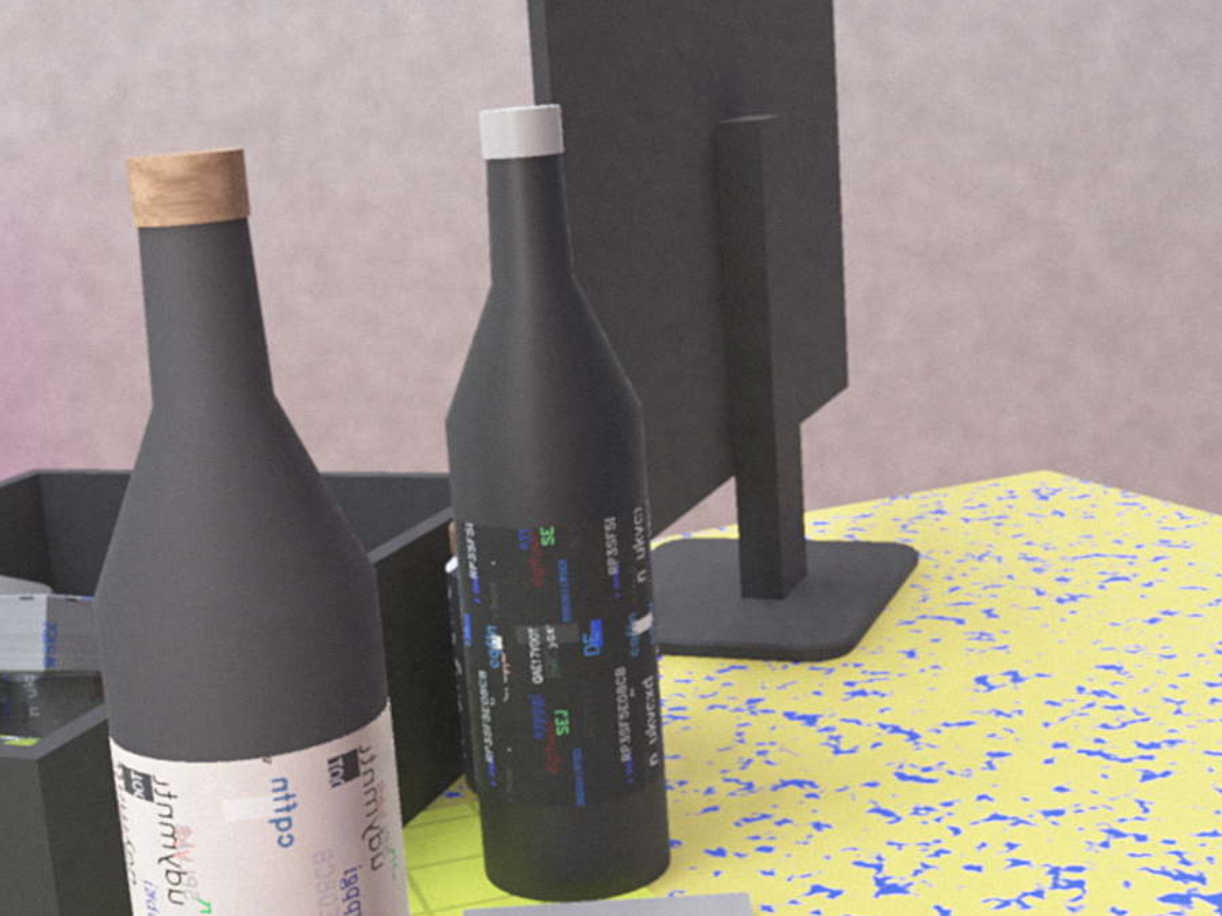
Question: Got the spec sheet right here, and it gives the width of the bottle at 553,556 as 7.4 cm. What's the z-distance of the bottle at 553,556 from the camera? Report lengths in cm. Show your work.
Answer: Actual size ≈ 7.4 cm (your figure)
Endpoints: (452, 511), (647, 498)
Size in the image = √((647 − 452)² + (511 − 498)²) = 195 px
Focal length ≈ 1890 px
Depth = focal length × actual size ÷ size in the image = 1890 × 7.4 ÷ 195 = 71.7 cm
